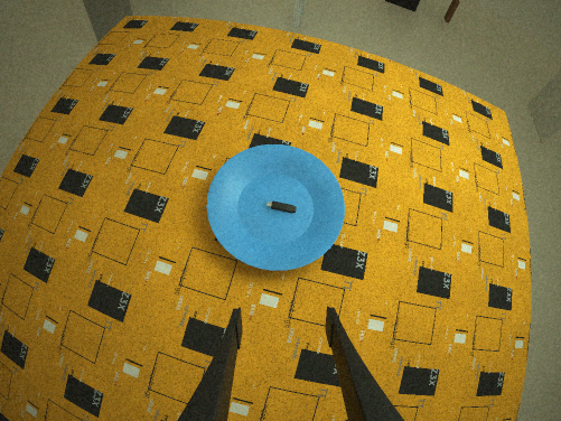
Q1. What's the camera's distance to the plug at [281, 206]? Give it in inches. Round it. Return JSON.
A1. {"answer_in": 16}

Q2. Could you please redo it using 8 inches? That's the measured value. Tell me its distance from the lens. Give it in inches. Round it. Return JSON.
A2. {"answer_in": 8}

